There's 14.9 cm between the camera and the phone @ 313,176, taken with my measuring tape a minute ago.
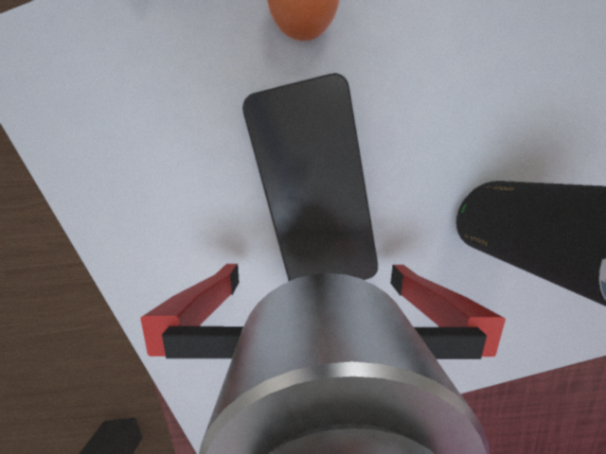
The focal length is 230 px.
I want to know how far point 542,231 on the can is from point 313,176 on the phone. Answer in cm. 11.6 cm.
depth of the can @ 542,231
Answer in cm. 10.5 cm.
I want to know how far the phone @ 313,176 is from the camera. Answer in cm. 14.9 cm.
